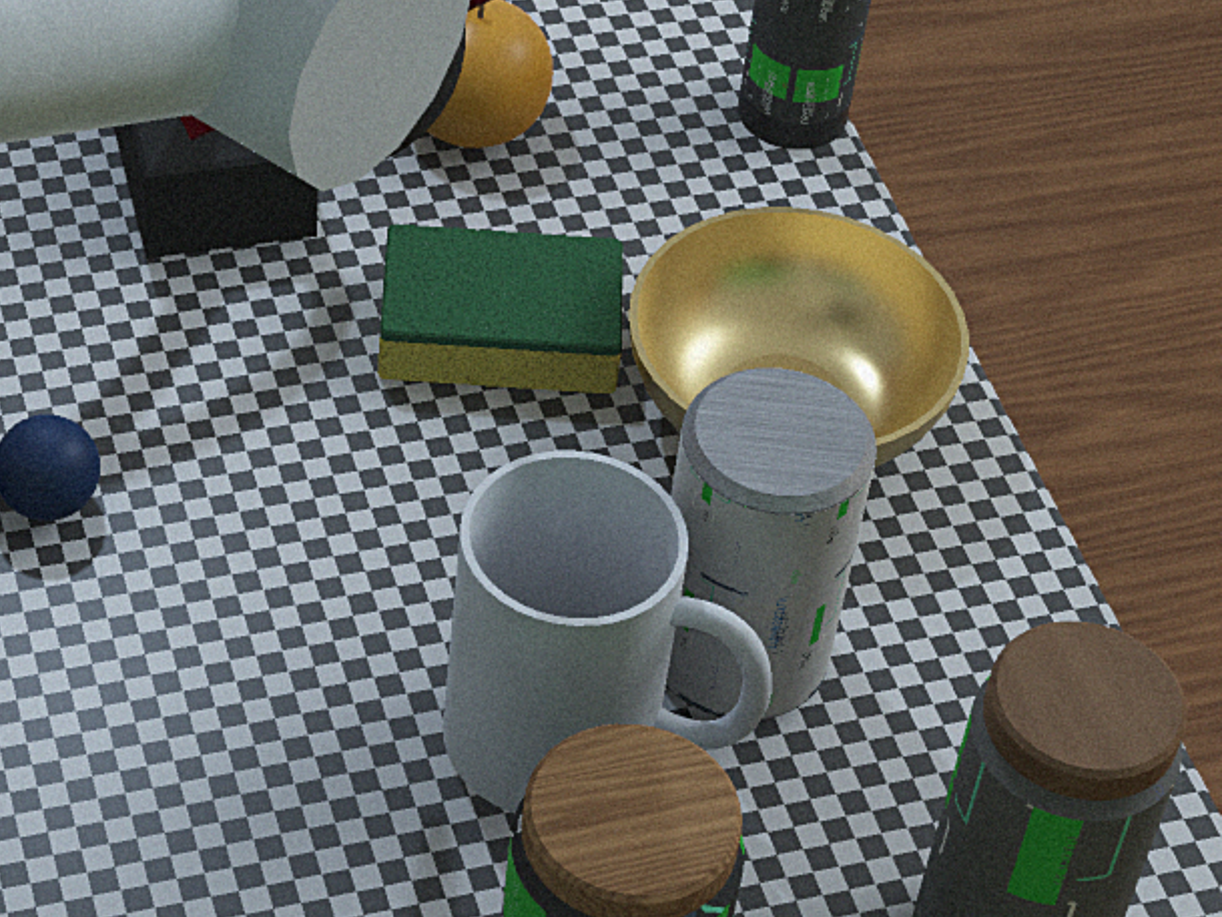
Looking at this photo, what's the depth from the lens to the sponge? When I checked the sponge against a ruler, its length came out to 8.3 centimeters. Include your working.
Actual span ≈ 8.3 cm (from the question)
Edges: (382, 301), (620, 316)
Span in the image = √((620 - 382)² + (316 - 301)²) = 238 px
Focal length ≈ 3200 px
Depth = focal length × actual span / span in the image = 3200 × 8.3 / 238 = 111.6 cm
